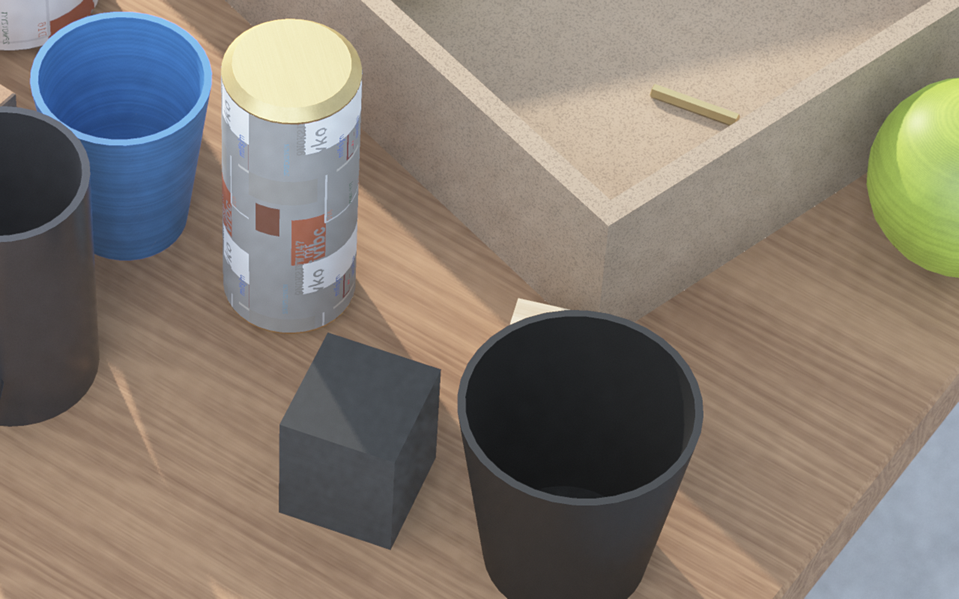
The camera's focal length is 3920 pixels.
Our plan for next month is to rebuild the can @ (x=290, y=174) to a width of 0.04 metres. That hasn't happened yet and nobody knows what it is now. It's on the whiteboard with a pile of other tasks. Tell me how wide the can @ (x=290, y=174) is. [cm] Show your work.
Distance ≈ 150.5 cm
Endpoints: (222, 176), (358, 176)
Size in pixels = 358 - 222 = 136 px
Actual size = distance × size in pixels / focal length = 150.5 × 136 / 3920 = 5.2 cm
